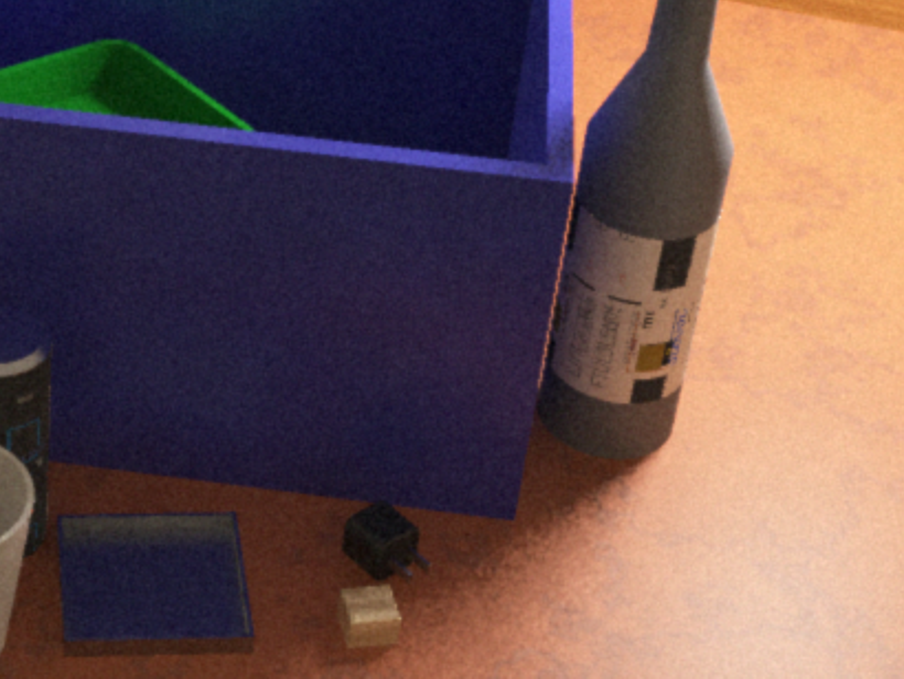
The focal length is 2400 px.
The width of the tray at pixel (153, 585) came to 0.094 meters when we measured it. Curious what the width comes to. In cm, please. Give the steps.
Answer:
Actual size ≈ 9.4 cm, as given
There's nothing to calculate: the width is 9.4 cm.
